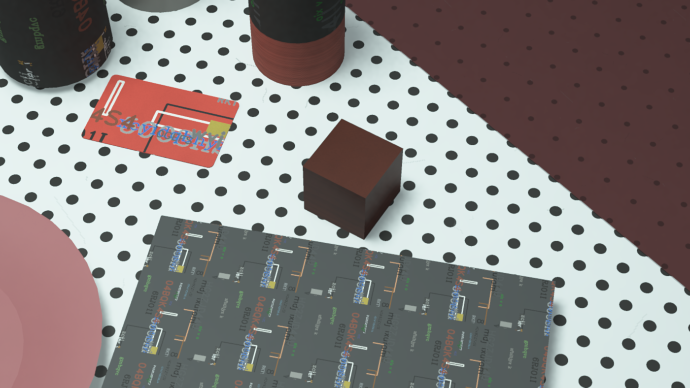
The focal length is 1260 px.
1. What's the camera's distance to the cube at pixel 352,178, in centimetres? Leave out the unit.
70.4
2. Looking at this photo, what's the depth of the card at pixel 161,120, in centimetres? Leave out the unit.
78
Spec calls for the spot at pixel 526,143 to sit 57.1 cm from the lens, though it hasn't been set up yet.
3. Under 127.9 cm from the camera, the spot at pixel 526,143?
No.
